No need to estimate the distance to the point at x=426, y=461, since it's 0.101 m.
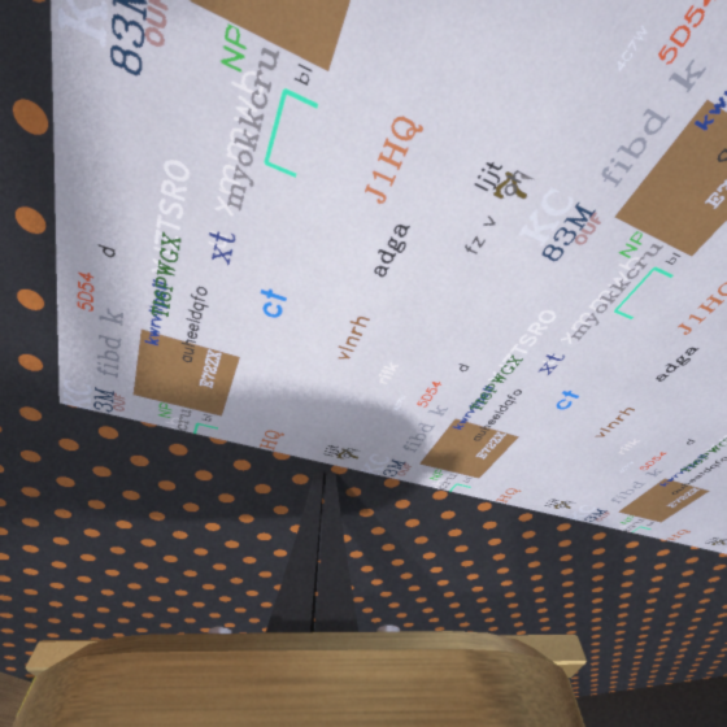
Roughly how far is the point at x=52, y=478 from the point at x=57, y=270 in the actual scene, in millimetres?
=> The segment joining the point at x=52, y=478 and the point at x=57, y=270 has a length of 59 millimetres.
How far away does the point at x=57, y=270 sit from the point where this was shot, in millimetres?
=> The depth of the point at x=57, y=270 is 66 millimetres.
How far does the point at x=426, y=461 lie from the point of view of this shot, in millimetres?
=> The point at x=426, y=461 has a depth from the camera of 101 millimetres.
